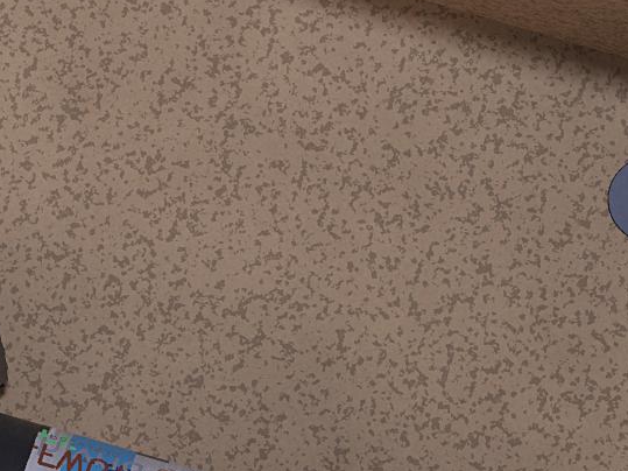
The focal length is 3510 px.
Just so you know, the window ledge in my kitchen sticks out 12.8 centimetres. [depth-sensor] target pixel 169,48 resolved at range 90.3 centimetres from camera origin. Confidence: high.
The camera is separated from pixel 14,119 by 90.2 centimetres.
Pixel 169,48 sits 90.3 centimetres from the camera.
